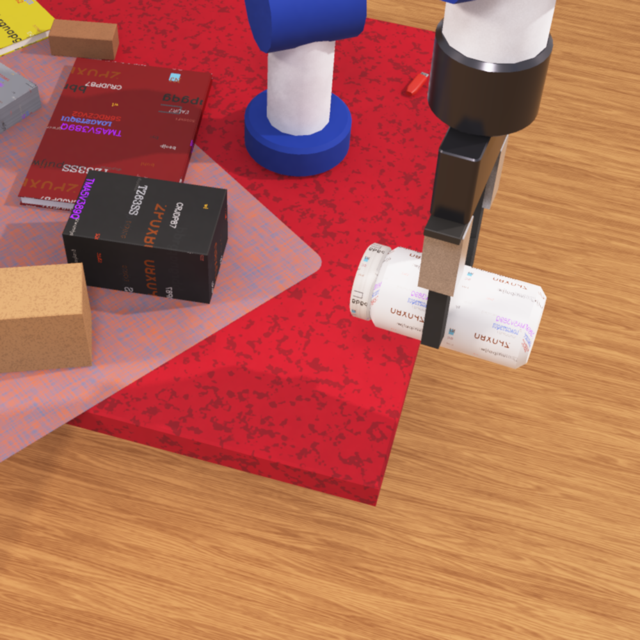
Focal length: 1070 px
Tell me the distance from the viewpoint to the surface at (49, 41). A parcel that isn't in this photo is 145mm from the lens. 1071mm
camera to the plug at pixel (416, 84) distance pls 1076mm
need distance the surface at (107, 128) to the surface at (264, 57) 196mm
